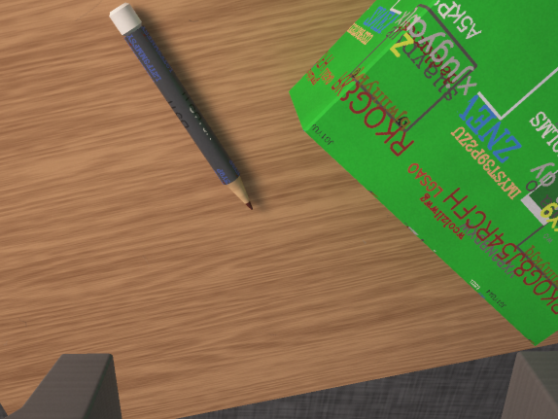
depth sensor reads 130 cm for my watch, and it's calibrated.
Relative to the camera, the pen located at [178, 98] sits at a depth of 18.8 cm.
